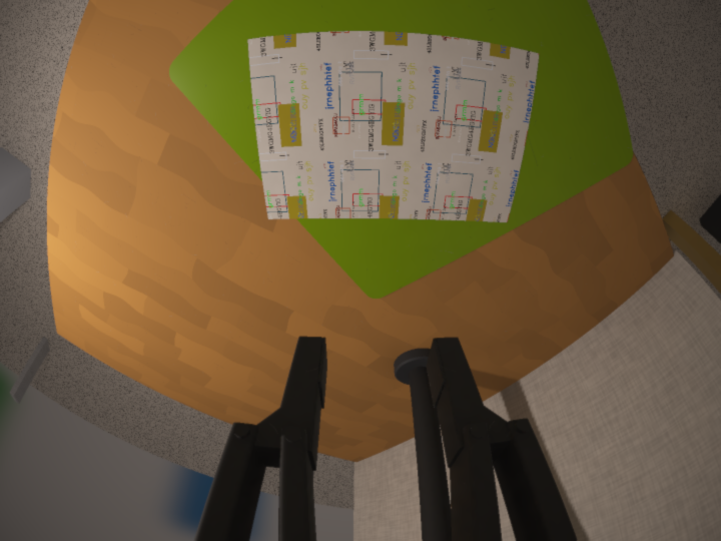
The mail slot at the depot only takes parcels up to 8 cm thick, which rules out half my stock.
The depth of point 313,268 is 43 cm.
